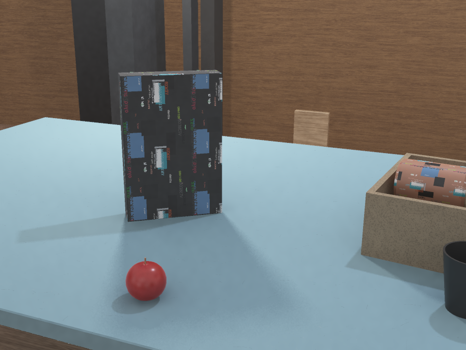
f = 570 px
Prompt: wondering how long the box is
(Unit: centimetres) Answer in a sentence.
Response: The span of the box along its longest direction is 30.3 cm.

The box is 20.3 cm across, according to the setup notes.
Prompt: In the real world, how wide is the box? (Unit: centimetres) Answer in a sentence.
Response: In reality, the box is 20.3 cm wide.

